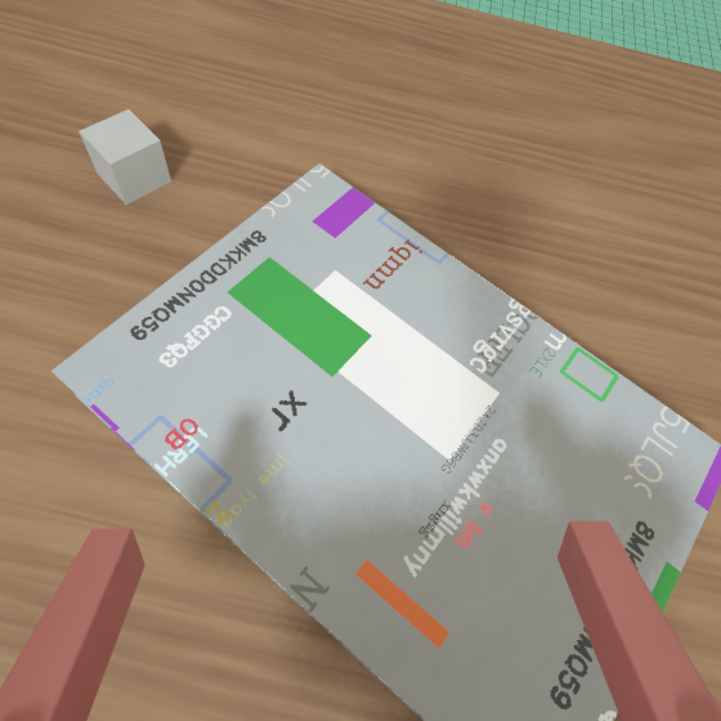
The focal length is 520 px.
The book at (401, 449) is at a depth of 7.5 inches.
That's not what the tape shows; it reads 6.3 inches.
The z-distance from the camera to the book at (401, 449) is 6.3 inches.
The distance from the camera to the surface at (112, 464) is 6.6 inches.
